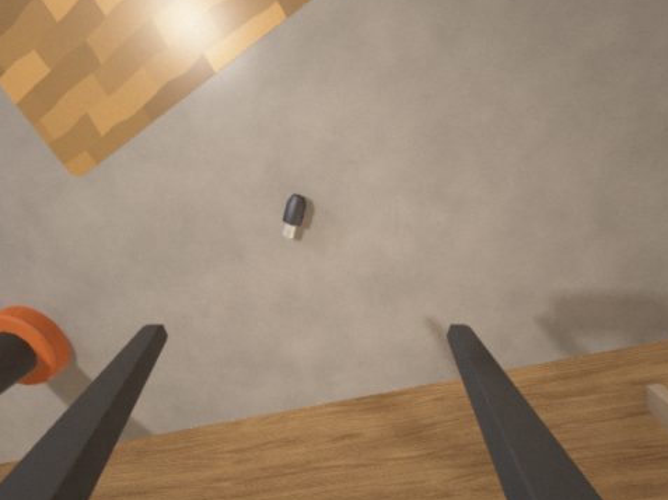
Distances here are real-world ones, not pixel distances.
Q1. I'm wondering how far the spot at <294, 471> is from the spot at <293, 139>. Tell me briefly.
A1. Estimated: 171.2 centimetres.

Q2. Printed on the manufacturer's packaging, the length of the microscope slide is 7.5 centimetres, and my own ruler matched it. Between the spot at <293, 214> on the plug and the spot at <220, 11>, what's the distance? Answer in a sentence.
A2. That's roughly 15.4 centimetres.

